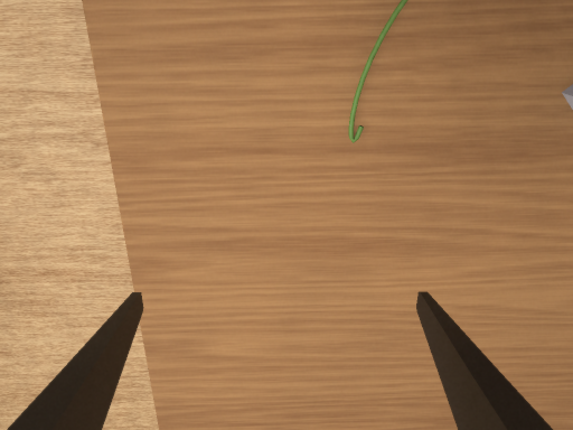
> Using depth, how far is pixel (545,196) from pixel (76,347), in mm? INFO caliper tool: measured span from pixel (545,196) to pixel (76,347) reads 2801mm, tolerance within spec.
It comes to 2801mm.
